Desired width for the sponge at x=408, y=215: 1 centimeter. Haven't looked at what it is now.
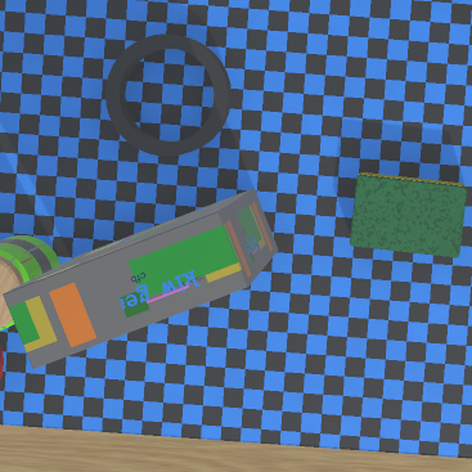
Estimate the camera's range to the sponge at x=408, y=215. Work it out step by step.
Physical size ~ 5.9 cm
Edge pixels: (404, 251), (412, 177)
Apparent size = sqrt((412 - 404)**2 + (251 - 177)**2) = 74 px
Focal length ~ 1360 px
Depth = focal length * physical size / apparent size = 1360 * 5.9 / 74 = 108.4 cm
